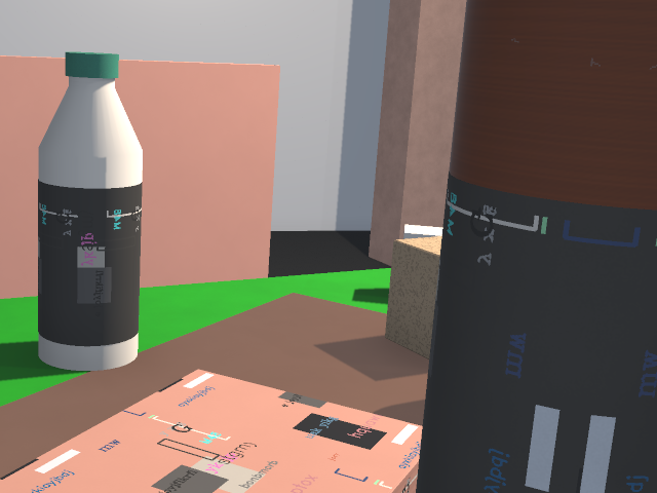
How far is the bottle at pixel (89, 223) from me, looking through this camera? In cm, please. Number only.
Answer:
50.7
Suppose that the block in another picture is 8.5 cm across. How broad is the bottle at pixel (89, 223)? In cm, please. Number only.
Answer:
5.8
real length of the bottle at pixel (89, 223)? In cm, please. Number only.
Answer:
18
